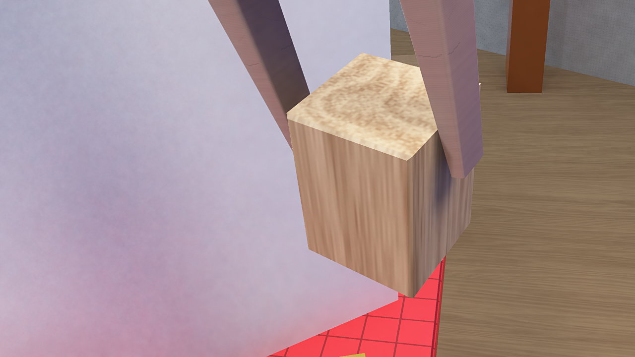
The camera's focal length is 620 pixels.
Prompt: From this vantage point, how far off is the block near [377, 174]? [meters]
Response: About 0.179 meters

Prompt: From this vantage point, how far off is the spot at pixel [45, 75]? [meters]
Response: About 0.292 meters

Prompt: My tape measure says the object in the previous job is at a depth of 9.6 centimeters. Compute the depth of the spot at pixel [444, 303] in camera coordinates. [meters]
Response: About 1.607 meters

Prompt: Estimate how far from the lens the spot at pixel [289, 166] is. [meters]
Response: About 0.377 meters

